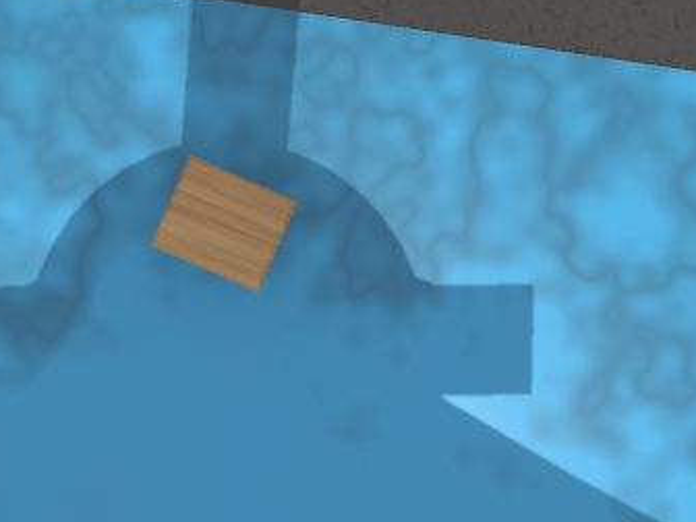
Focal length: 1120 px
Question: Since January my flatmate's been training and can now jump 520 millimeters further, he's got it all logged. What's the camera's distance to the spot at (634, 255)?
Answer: Around 226 millimeters.

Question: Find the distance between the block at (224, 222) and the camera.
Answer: Around 211 millimeters.

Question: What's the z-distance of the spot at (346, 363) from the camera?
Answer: Around 223 millimeters.

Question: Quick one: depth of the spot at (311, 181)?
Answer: Around 223 millimeters.

